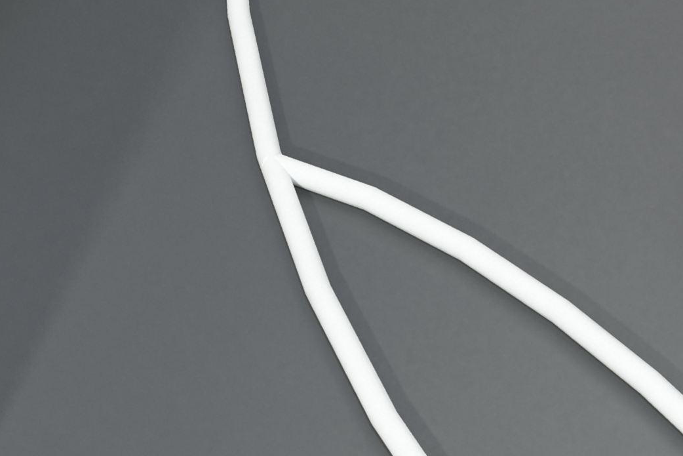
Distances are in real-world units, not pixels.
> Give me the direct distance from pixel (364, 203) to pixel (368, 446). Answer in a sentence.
A straight line from pixel (364, 203) to pixel (368, 446) would be 6.5 cm long.
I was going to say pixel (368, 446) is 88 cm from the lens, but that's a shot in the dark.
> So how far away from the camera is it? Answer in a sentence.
The camera depth at pixel (368, 446) is 41.5 cm.
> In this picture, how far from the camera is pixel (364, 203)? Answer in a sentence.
Pixel (364, 203) is at a depth of 46.1 cm.
